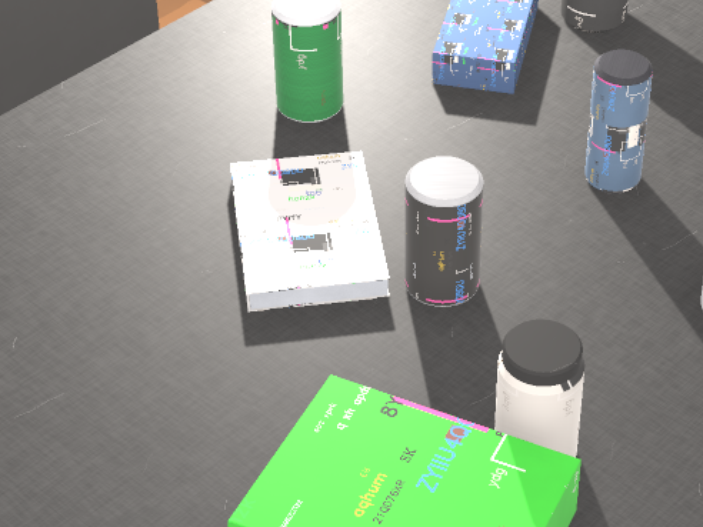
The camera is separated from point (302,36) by 1.69 metres.
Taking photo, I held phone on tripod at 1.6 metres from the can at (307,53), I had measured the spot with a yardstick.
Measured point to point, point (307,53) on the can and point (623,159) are 0.3 metres apart.
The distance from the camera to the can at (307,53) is 1.6 metres.
